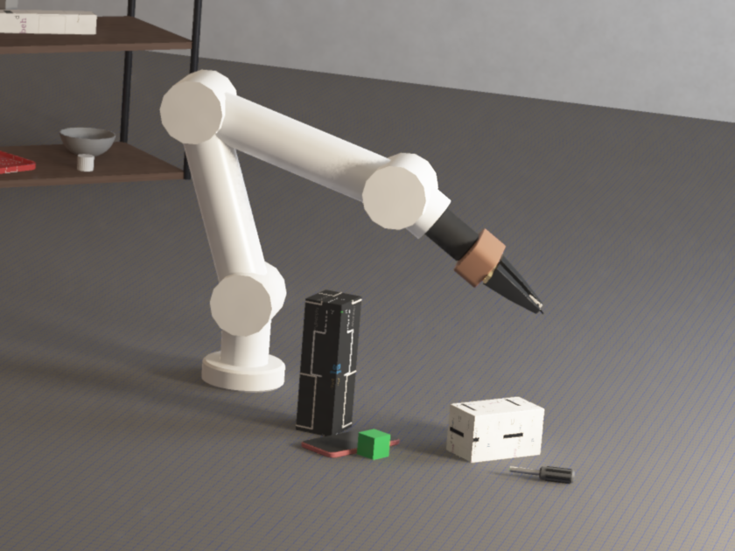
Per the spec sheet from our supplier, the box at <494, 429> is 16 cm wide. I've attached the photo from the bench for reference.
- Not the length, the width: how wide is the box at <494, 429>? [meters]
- 0.16 m.
